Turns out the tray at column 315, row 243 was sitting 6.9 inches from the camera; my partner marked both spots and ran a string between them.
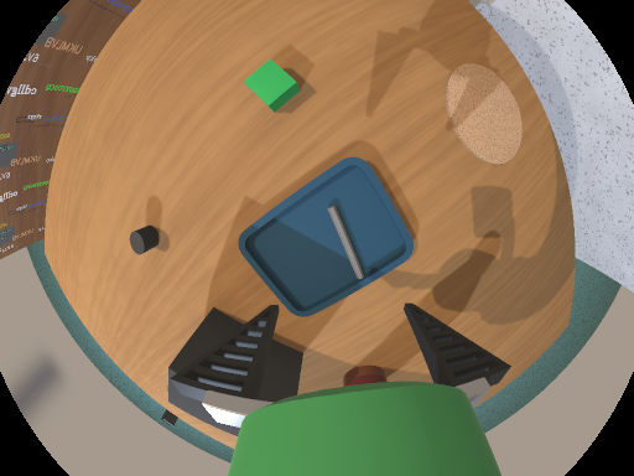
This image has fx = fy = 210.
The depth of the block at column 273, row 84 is 4.9 inches.
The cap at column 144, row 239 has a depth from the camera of 6.4 inches.
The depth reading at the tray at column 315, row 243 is 6.9 inches.
